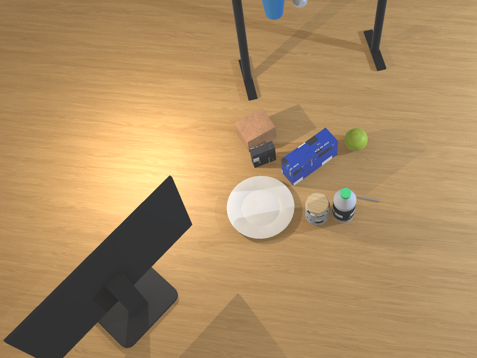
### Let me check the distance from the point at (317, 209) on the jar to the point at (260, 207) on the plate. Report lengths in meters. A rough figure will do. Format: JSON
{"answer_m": 0.2}

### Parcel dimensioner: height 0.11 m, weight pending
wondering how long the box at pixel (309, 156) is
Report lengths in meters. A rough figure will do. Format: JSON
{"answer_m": 0.2}

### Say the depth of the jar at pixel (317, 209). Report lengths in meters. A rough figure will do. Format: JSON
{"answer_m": 2}

